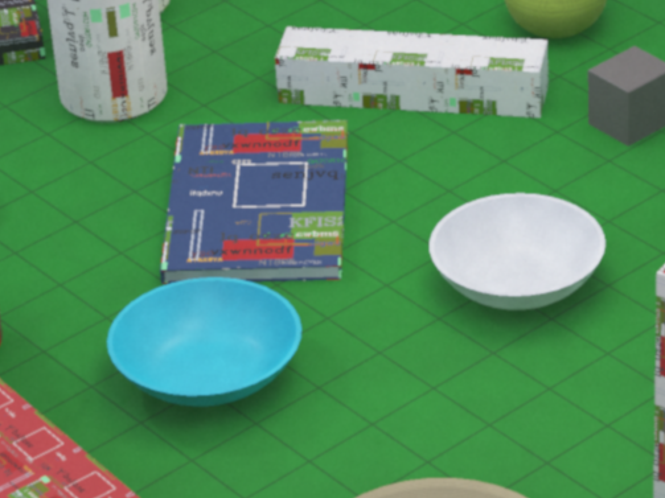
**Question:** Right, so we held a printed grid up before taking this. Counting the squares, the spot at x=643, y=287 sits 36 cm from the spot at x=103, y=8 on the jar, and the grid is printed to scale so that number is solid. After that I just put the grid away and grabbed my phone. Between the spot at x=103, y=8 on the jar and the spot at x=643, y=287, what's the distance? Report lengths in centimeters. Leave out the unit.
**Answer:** 36

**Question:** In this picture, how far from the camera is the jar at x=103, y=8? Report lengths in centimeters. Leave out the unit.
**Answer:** 176

